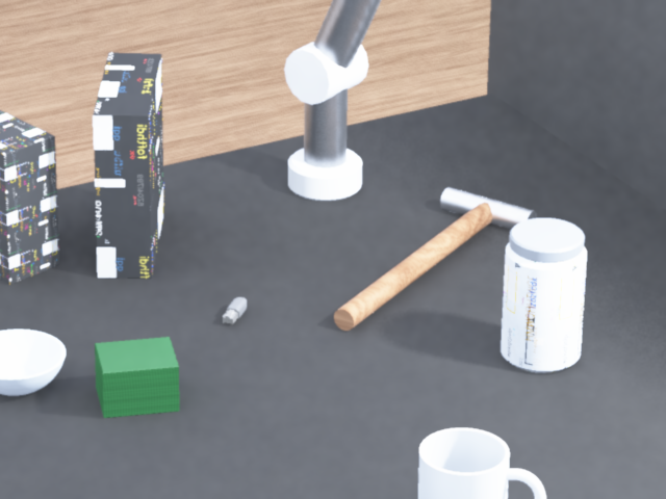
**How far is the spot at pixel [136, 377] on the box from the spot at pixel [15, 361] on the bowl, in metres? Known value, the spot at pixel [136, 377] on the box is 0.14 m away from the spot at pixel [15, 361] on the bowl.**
0.14 m.

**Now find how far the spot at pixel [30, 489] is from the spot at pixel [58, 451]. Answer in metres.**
0.06 m.

